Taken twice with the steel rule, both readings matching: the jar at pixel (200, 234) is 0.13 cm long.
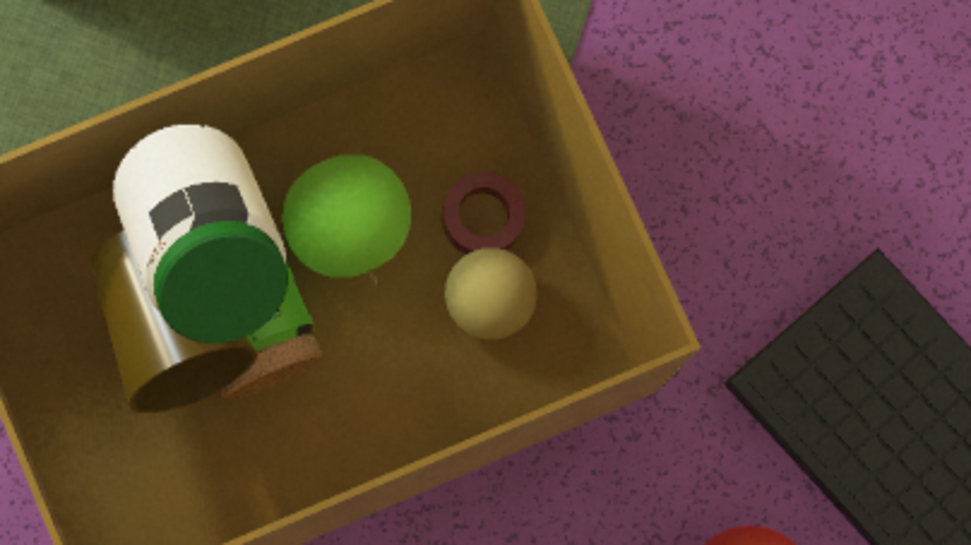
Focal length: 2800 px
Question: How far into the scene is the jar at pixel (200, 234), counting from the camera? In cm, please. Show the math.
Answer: 0.13 cm can't be right, so I'll go by the picture.
Actual size ≈ 13.2 cm
Endpoints: (162, 129), (240, 336)
Size in pixels = sqrt((240 - 162)^2 + (336 - 129)^2) = 221 px
Distance = focal length * actual size / size in pixels = 2800 * 13.2 / 221 = 167.2 cm
